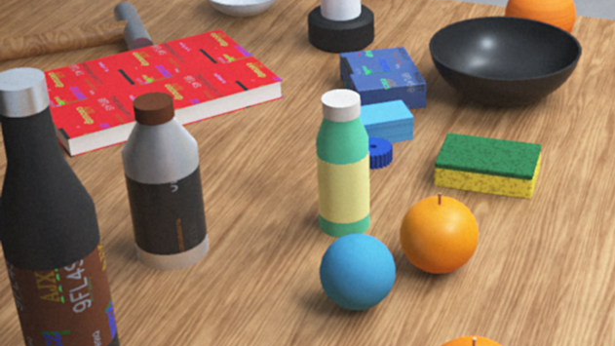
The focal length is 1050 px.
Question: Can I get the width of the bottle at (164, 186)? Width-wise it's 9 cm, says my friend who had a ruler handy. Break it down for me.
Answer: True size = 9.0 cm (given)
There's nothing to calculate: the width is 9.0 cm.
